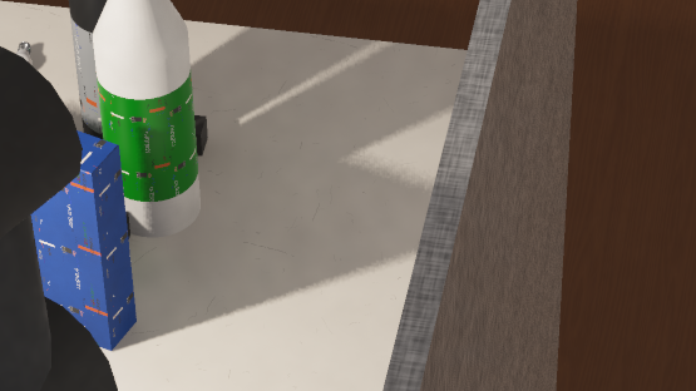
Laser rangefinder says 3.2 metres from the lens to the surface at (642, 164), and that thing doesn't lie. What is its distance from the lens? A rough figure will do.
3.2 metres

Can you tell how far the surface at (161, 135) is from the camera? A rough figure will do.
2 metres

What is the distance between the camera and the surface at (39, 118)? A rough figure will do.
1.4 metres

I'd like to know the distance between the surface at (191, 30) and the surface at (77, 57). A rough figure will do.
0.2 metres

